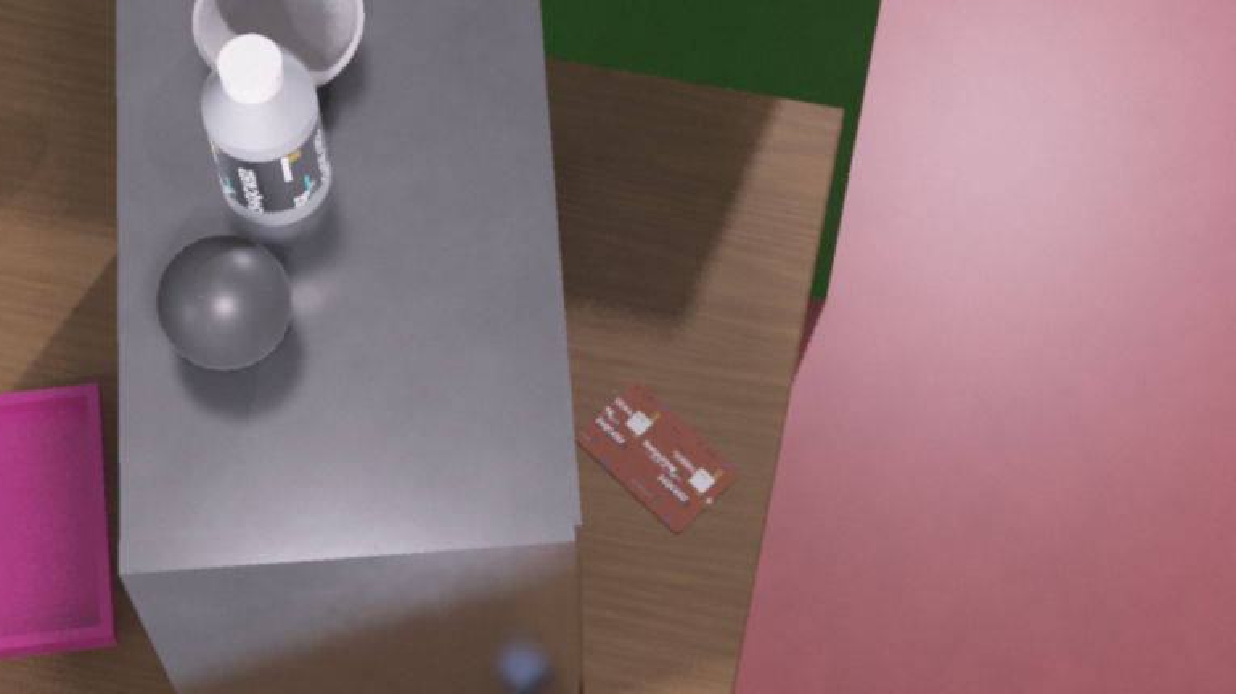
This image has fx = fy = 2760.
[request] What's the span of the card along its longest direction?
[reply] 0.08 metres.
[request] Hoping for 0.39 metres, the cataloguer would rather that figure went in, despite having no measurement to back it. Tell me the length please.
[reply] Around 0.08 metres long.
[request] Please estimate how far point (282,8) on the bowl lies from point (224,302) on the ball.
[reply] 0.2 metres
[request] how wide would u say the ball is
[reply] It's about 0.06 metres across.
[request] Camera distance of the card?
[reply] It's about 1.64 metres away.
